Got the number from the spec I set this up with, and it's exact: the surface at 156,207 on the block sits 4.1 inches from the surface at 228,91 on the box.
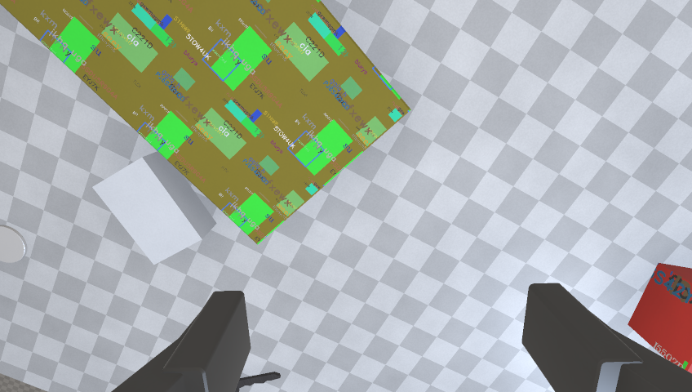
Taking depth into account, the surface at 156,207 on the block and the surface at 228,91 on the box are 4.1 inches apart.
